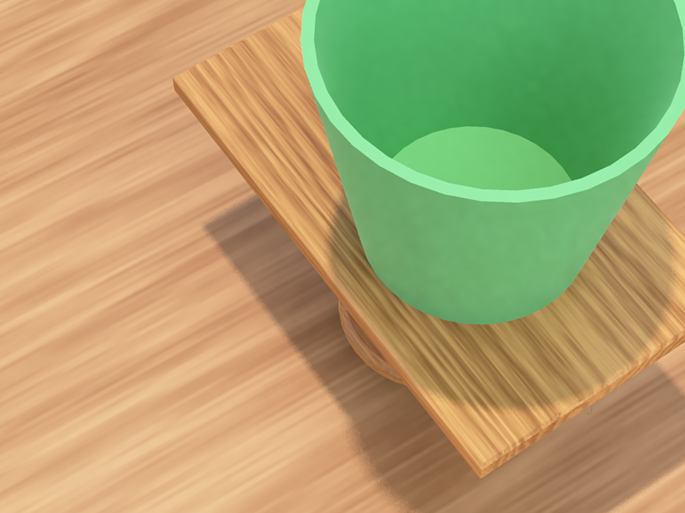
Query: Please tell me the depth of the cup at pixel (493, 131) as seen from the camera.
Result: About 17.6 inches from the camera.
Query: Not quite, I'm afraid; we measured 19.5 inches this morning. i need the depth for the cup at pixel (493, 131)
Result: The depth is 19.5 inches.
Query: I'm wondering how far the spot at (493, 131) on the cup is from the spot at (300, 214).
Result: Straight line: 2.5 inches.
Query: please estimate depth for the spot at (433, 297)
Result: 17.9 inches.
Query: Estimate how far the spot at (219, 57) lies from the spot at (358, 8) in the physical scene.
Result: It comes to 3.6 inches.
